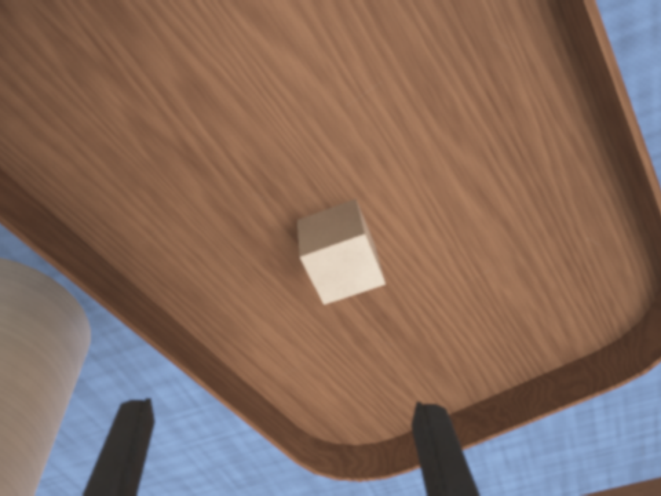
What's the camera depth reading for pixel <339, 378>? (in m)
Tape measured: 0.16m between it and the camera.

0.16

